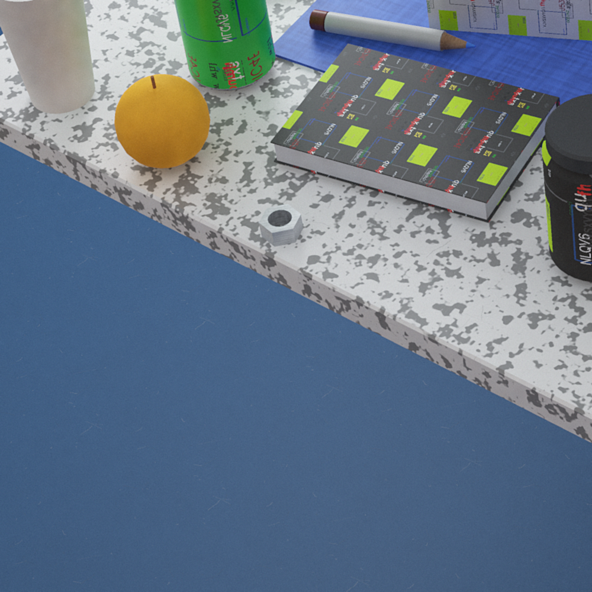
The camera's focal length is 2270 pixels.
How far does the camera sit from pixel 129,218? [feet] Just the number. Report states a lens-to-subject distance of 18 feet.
18
